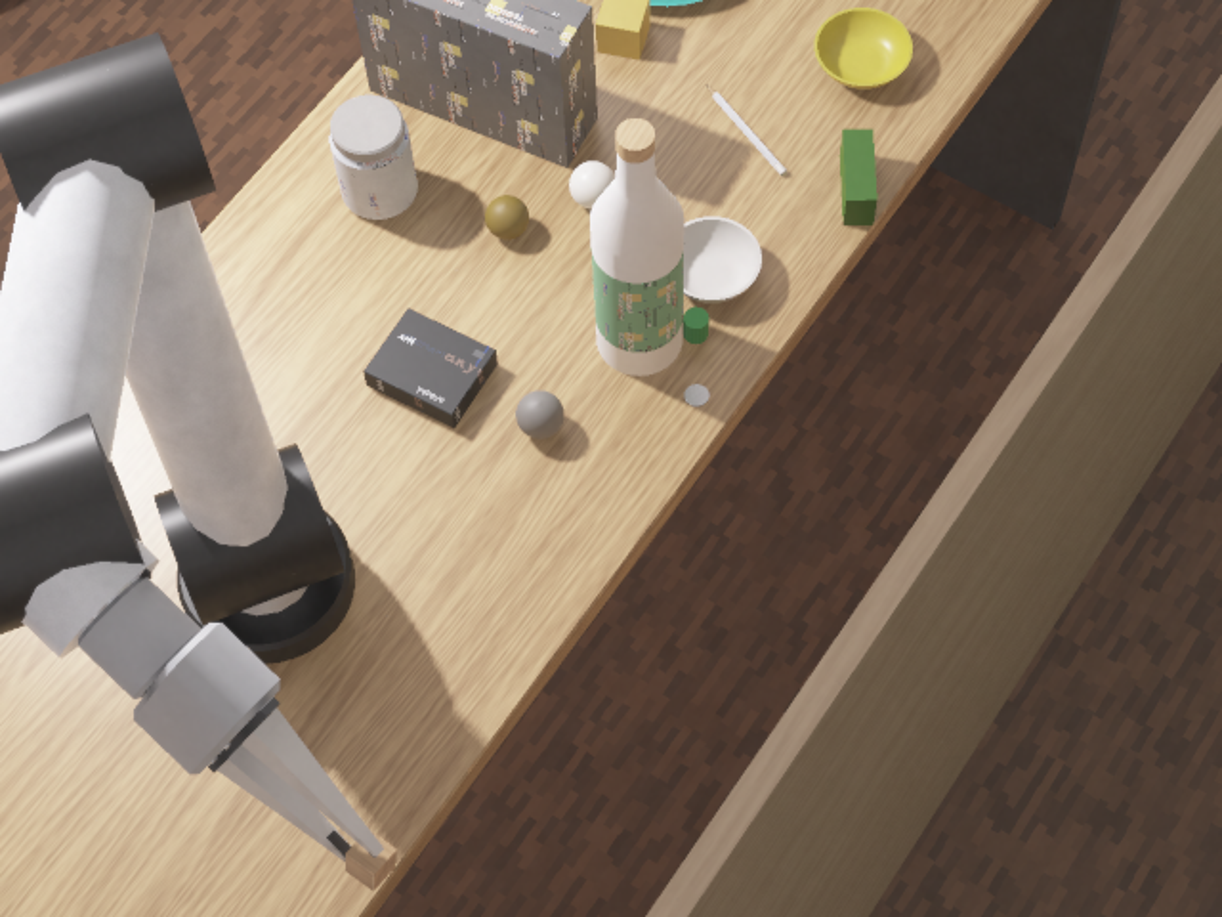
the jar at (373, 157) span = 0.11 meters
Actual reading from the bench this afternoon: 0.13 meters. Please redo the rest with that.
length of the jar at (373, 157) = 0.13 meters
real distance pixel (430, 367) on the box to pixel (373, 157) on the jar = 0.22 meters
